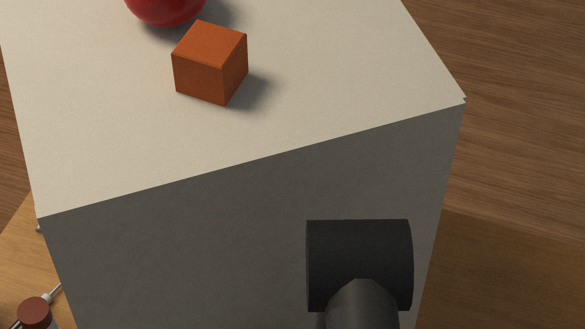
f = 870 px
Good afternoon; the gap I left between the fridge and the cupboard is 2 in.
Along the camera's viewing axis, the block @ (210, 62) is 23 in out.
